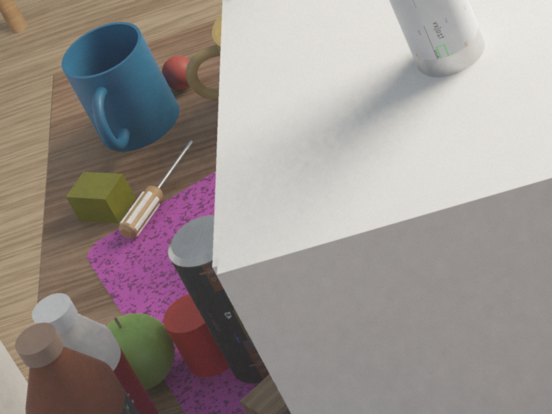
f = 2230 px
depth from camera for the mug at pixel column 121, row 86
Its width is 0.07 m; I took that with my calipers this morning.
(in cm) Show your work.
True span = 7.0 cm (your figure)
Endpoints: (83, 107), (158, 66)
Span in pixels = sqrt((158 - 83)**2 + (107 - 66)**2) = 85 px
Depth = focal length * true span / span in pixels = 2230 * 7.0 / 85 = 183.6 cm
